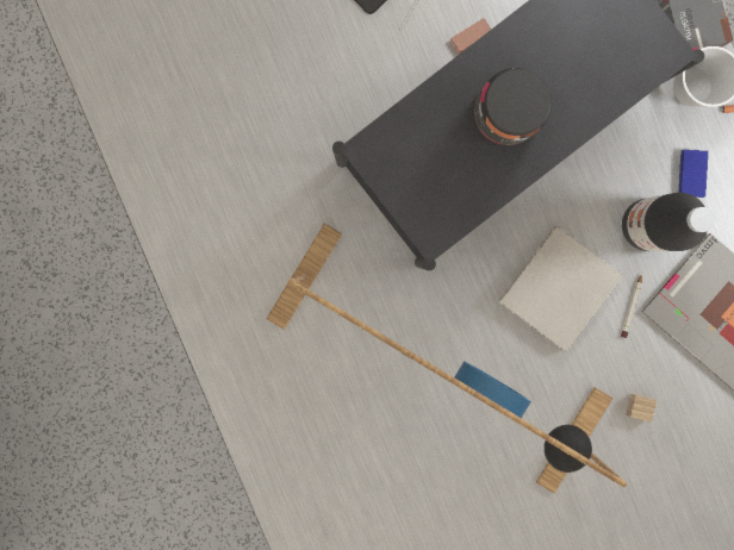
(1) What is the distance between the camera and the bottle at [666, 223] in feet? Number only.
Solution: 5.4
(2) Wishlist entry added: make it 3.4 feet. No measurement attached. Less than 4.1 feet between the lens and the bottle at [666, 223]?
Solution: No
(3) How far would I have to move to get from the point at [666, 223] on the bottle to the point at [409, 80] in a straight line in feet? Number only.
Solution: 1.4
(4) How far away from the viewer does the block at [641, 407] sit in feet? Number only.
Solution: 6
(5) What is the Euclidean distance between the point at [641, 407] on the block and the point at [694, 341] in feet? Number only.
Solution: 0.4
